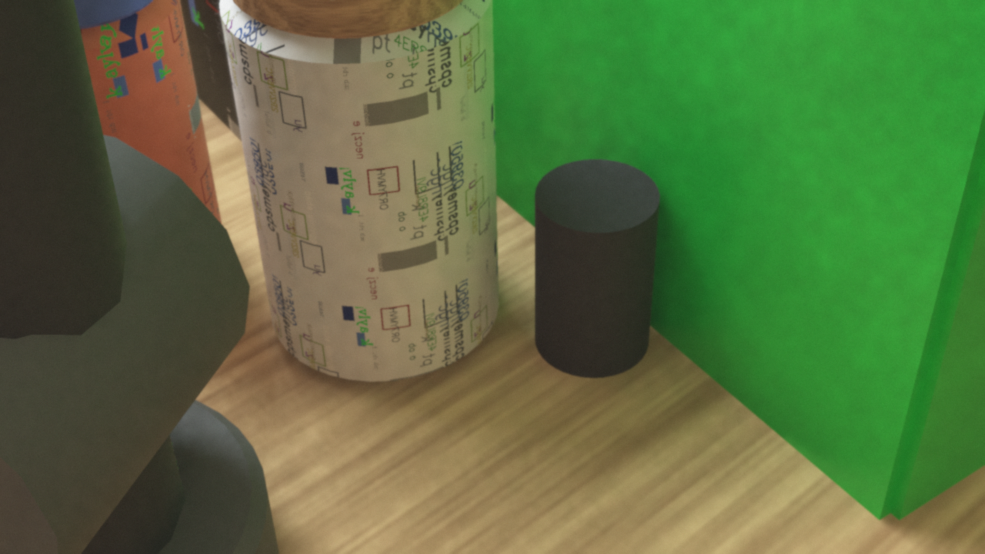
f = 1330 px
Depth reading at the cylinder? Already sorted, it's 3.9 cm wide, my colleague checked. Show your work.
Physical span ~ 3.9 cm (given)
Opposite edges: (535, 268), (653, 268)
Span in the image = 653 - 535 = 118 px
Distance = focal length * physical span / span in the image = 1330 * 3.9 / 118 = 44.0 cm
